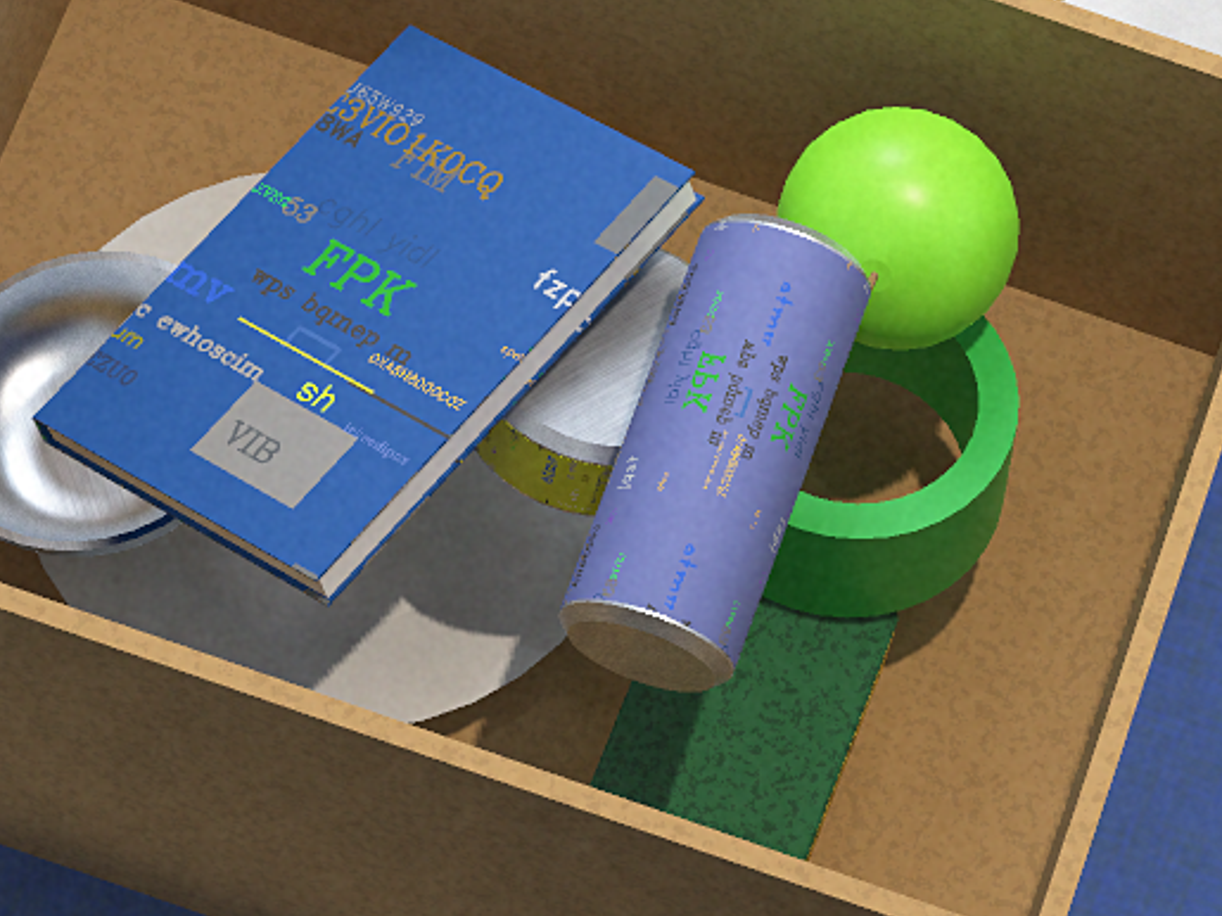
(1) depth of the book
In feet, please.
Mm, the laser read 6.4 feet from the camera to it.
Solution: You said it's 6.4 feet.
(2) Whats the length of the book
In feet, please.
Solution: It's 0.6 feet long.
